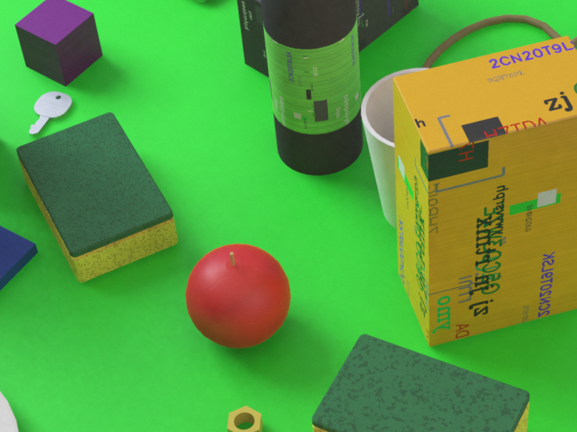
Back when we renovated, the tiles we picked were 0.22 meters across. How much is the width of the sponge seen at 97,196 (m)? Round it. 0.07 meters
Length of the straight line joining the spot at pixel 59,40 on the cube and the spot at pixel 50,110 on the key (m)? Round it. 0.05 meters
